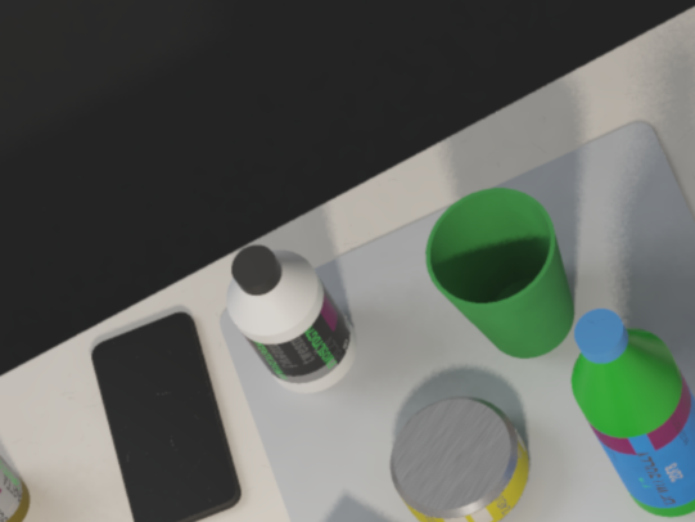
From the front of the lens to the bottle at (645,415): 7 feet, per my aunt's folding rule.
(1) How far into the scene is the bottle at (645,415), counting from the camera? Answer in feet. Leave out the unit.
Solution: 7
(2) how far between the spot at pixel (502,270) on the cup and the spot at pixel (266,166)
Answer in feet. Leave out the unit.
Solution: 2
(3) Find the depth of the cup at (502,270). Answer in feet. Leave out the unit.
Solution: 8
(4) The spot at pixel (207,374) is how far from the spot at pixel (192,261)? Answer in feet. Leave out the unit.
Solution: 2
